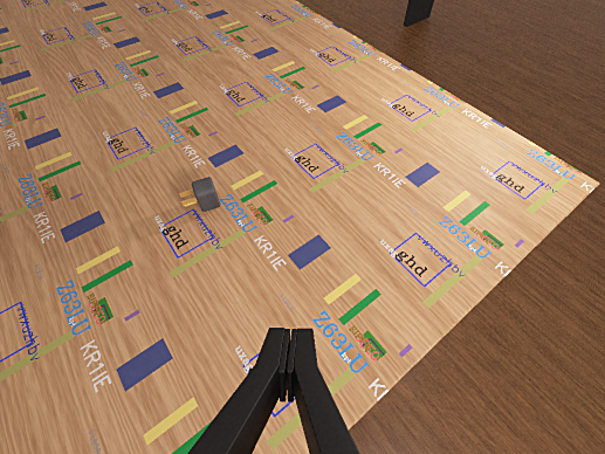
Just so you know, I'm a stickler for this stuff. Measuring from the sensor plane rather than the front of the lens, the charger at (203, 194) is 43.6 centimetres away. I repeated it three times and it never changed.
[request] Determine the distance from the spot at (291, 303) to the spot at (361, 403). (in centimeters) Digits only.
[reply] 12.6
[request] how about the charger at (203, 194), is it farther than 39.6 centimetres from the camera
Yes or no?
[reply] Yes.
